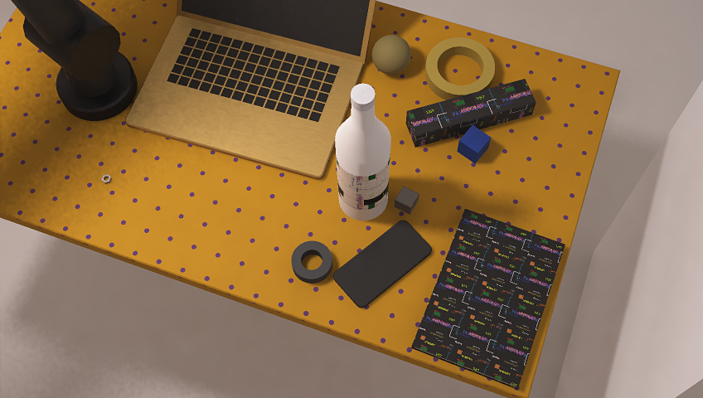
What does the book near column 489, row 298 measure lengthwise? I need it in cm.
23.2 cm

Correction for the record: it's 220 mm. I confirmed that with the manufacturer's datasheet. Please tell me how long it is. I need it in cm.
22 cm

